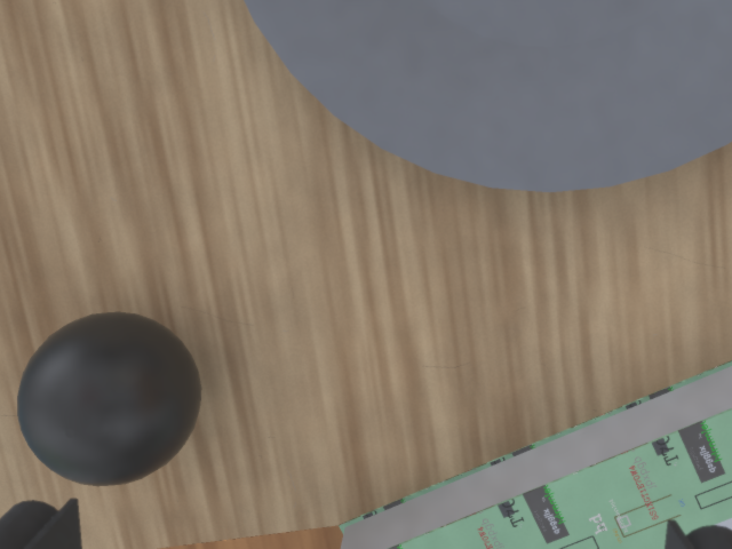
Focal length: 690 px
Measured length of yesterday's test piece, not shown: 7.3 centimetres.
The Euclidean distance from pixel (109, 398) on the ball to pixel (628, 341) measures 17.2 centimetres.
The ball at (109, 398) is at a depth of 20.6 centimetres.
